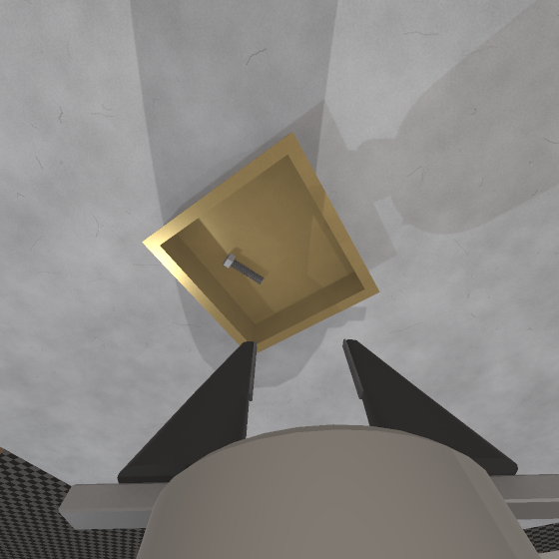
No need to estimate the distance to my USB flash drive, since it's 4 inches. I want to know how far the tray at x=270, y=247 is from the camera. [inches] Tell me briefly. Maybe 6.9 inches.
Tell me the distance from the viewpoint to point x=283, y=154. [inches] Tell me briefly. I'd say 5 inches.
